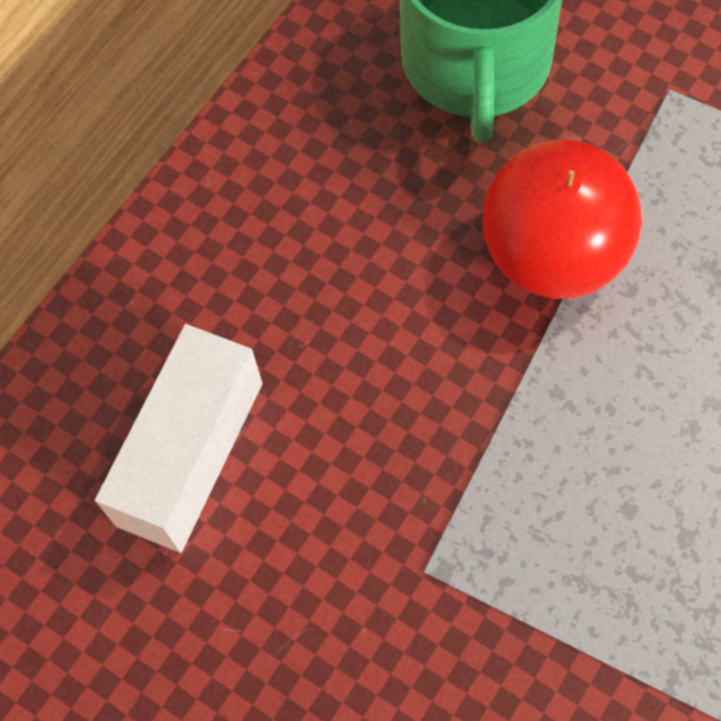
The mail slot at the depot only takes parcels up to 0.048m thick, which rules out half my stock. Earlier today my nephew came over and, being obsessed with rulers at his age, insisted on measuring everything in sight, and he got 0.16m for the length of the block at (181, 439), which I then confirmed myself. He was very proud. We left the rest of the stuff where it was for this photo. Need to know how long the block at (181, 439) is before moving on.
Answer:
0.16m
